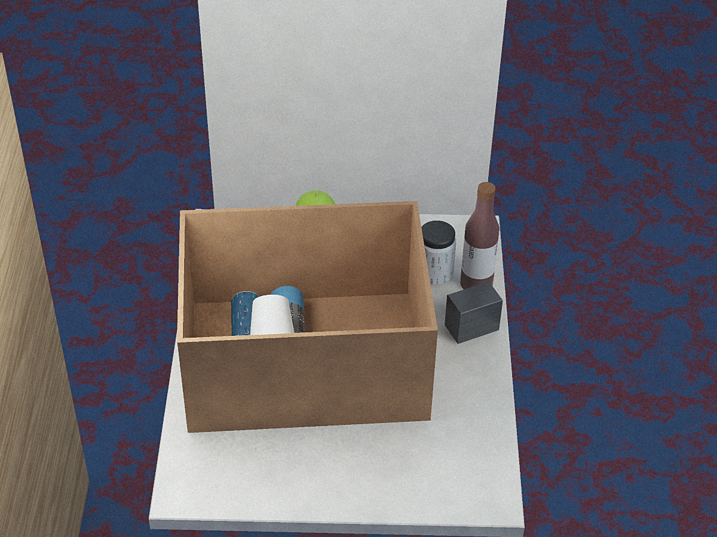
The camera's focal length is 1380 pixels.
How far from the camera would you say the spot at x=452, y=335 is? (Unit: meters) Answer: 2.42
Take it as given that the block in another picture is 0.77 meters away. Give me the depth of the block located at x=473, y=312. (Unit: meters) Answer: 2.37
